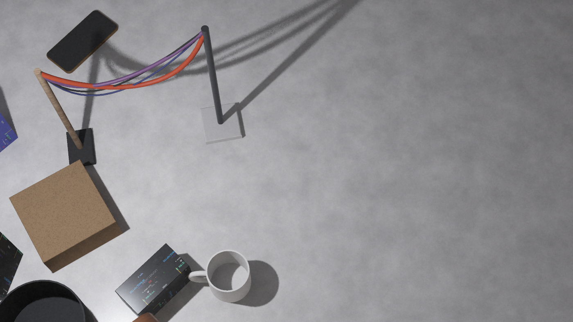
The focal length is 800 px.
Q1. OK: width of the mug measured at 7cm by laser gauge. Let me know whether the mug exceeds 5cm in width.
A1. yes

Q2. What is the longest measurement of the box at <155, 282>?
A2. 10cm end to end.

